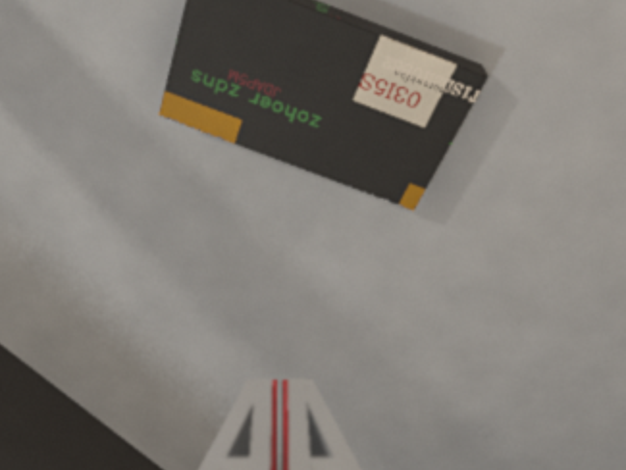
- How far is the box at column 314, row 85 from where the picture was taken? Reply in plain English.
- Looks like 34.3 cm.
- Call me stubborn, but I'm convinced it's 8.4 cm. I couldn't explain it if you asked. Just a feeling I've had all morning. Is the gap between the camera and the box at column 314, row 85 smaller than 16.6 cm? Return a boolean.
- False
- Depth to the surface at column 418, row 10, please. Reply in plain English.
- Estimated at 33.7 cm.
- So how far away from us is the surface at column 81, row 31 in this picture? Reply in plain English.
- About 36.4 cm.
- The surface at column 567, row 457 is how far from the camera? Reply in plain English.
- Looks like 53.9 cm.
